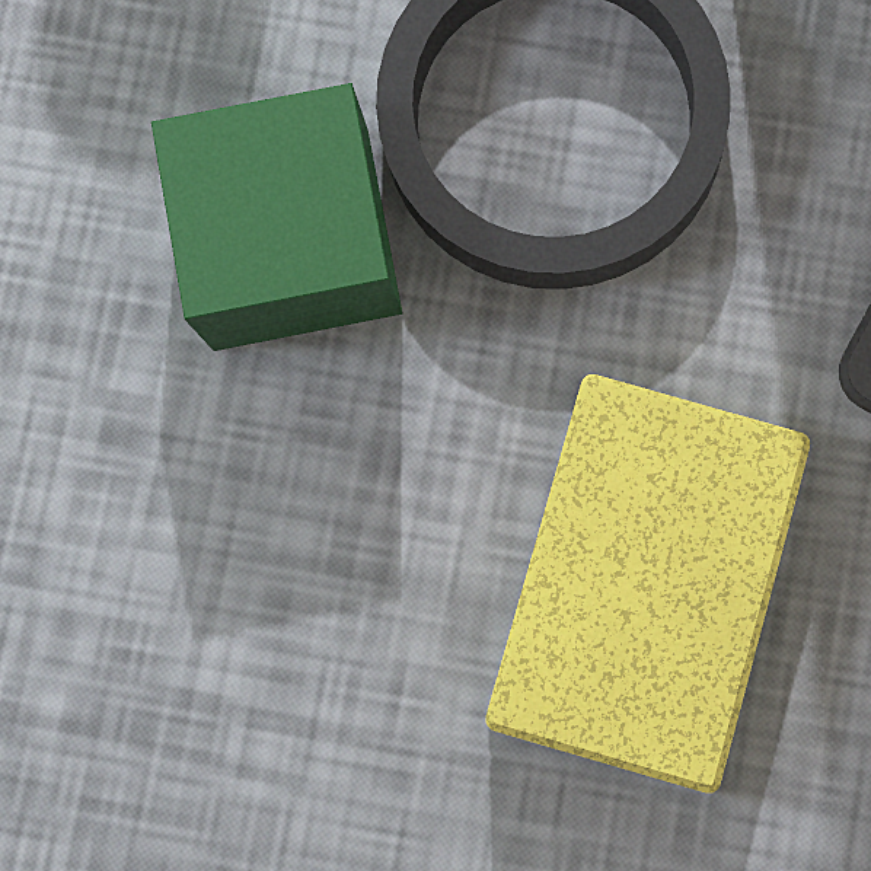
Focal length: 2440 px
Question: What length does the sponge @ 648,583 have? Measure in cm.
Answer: 9.5

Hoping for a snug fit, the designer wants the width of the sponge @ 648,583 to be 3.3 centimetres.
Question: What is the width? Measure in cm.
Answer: 6.2

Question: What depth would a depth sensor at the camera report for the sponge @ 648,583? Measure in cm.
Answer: 62.7

